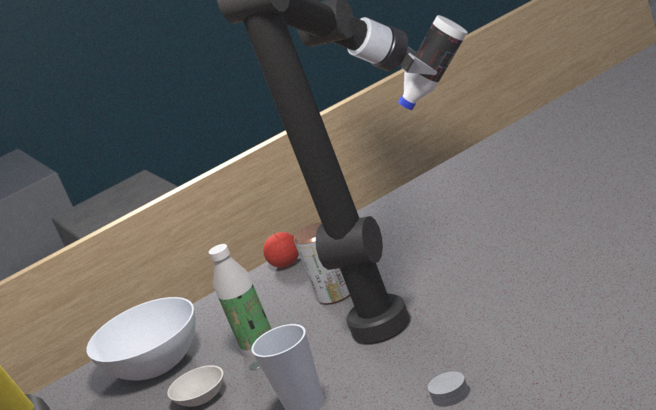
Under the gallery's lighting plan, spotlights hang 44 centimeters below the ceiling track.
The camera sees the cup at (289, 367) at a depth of 186 centimeters.
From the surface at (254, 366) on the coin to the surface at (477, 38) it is 107 centimeters.
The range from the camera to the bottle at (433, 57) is 237 centimeters.
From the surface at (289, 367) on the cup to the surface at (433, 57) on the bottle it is 75 centimeters.
